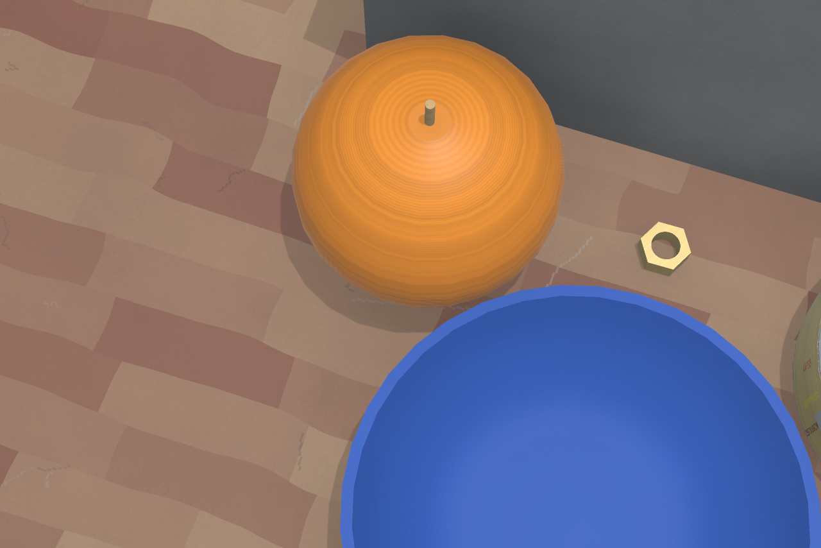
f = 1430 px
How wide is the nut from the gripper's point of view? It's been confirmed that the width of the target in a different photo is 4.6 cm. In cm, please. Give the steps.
Distance from the camera ≈ 40.7 cm
Edges: (639, 242), (688, 256)
Size in pixels = √((688 − 639)² + (256 − 242)²) = 51 px
Real size = distance from the camera × size in pixels / focal length = 40.7 × 51 / 1430 = 1.5 cm
